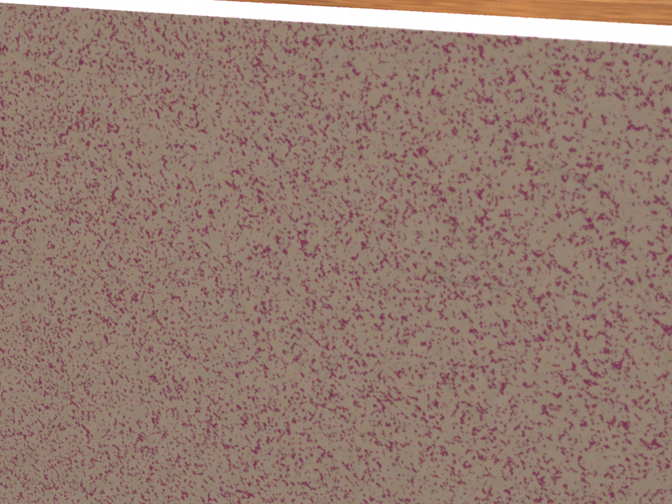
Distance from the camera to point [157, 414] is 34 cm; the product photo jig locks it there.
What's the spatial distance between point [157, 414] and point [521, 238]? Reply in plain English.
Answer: 12 cm
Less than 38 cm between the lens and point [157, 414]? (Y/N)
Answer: Y.
